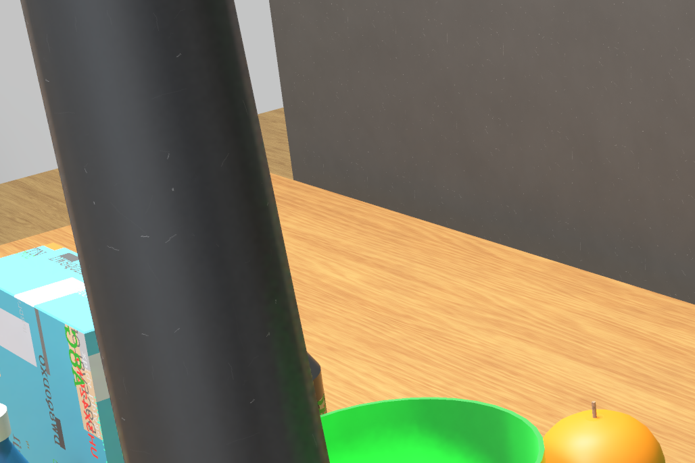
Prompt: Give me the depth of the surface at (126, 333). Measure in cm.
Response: Maybe 59.6cm.

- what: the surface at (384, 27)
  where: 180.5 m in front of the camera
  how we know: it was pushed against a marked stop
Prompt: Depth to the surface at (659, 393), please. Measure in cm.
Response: Close to 129cm.

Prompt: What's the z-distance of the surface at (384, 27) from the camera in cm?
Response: Roughly 180.5cm. The 180.5 m figure must have the wrong number or unit.

